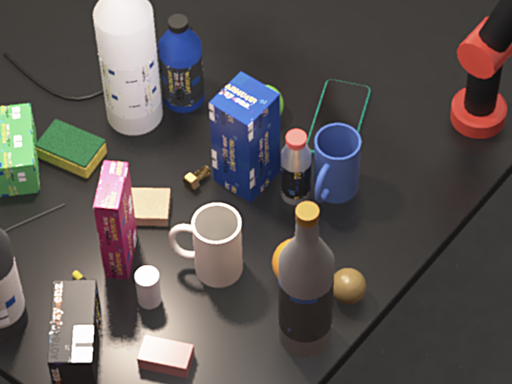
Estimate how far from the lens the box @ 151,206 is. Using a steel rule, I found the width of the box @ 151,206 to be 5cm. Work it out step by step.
True size ≈ 5.0 cm (your figure)
Edge pixels: (134, 207), (169, 207)
Size in pixels = 169 - 134 = 35 px
Focal length ≈ 1560 px
Distance = focal length · true size / size in pixels = 1560 · 5.0 / 35 = 222.9 cm
